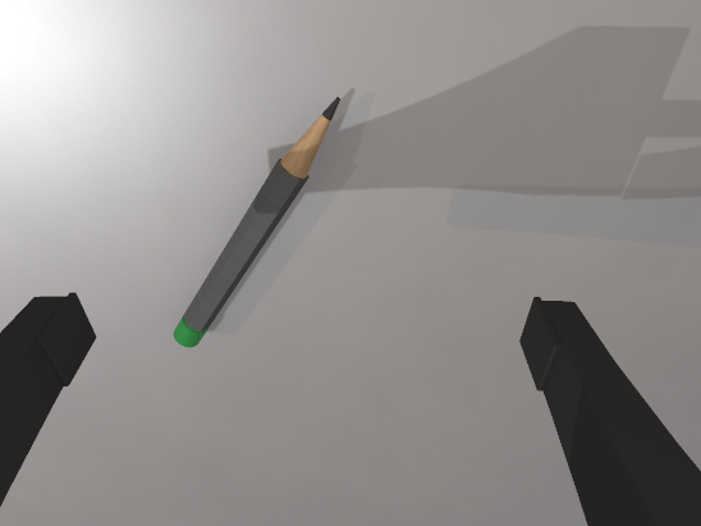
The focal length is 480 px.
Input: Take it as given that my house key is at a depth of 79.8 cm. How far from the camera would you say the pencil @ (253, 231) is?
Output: 14.8 cm
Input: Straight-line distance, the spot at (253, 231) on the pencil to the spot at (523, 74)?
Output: 8.8 cm
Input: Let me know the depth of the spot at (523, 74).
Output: 12.9 cm
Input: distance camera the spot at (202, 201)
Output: 15.3 cm
